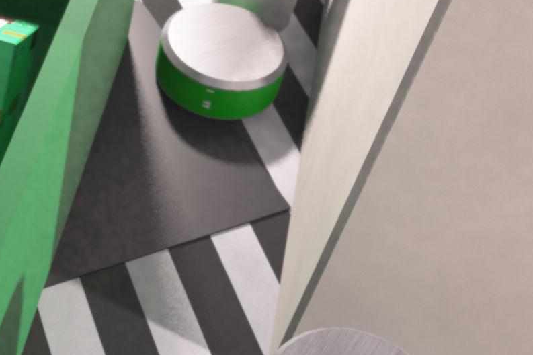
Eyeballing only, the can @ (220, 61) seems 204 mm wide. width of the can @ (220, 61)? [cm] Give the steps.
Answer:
Distance ≈ 65.2 cm
Edge pixels: (160, 41), (280, 81)
Apparent span = √((280 − 160)² + (81 − 41)²) = 126 px
Focal length ≈ 1010 px
Actual span = distance × apparent span ÷ focal length = 65.2 × 126 ÷ 1010 = 8.1 cm
